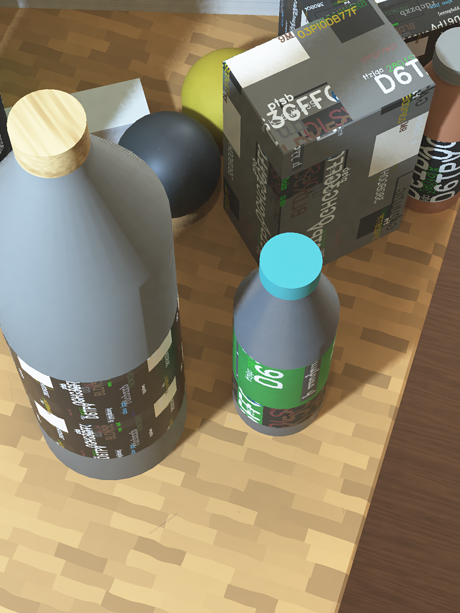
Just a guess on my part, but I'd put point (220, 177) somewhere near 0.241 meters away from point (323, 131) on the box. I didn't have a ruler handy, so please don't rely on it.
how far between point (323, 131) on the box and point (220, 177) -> 0.183 meters
